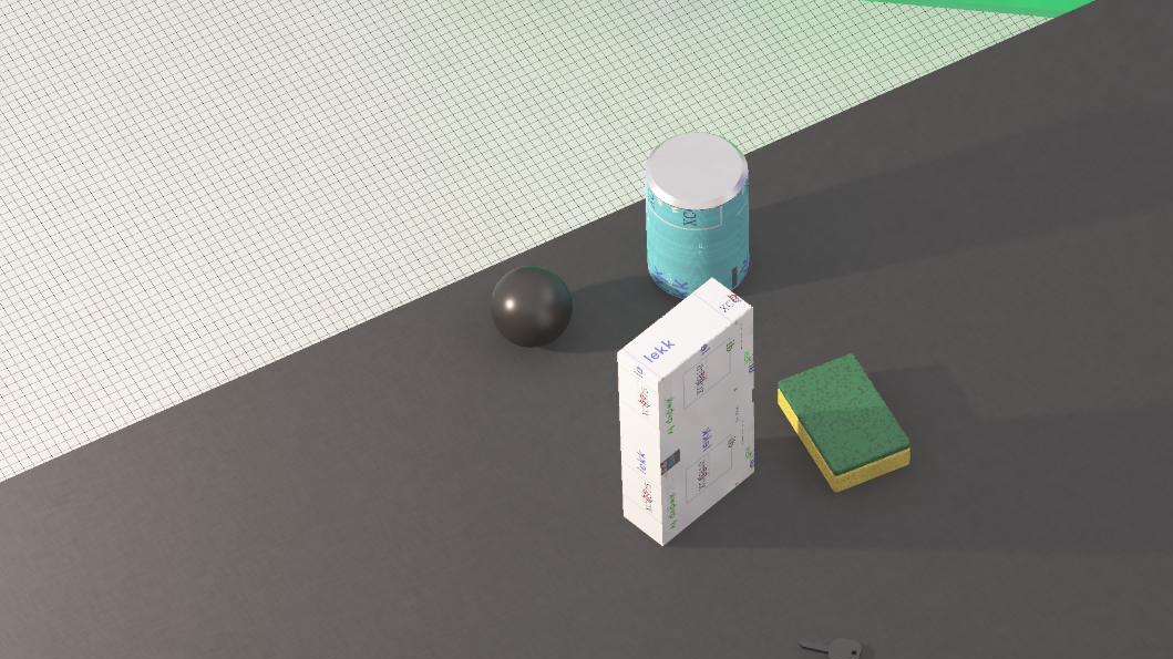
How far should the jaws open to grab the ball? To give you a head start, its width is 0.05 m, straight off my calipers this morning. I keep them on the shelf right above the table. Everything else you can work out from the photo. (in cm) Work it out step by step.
Actual span ≈ 5.0 cm (as stated)
No estimate is needed, so the answer is 5.0 cm.
